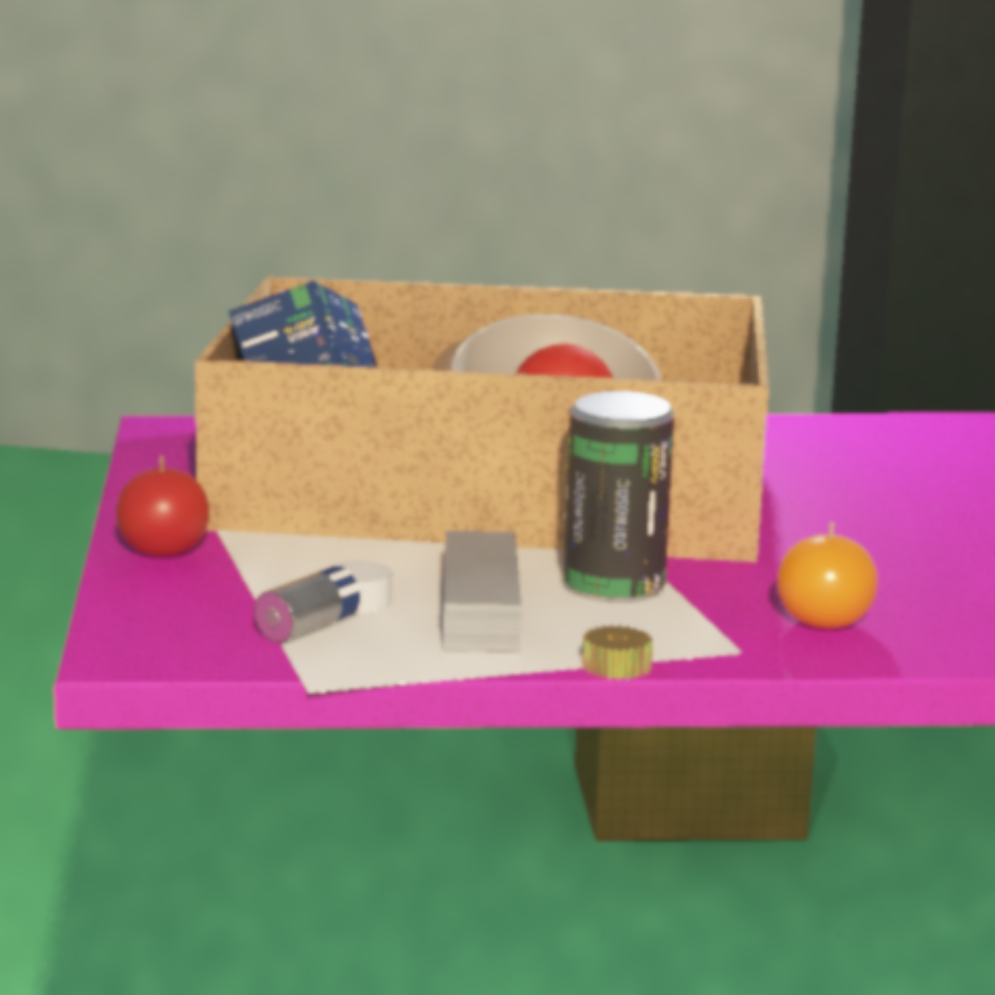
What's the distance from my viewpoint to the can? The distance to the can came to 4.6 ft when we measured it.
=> 4.6 ft
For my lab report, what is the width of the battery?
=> 0.1 ft
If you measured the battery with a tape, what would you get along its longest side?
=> 0.2 ft
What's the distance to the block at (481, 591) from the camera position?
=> 4.5 ft
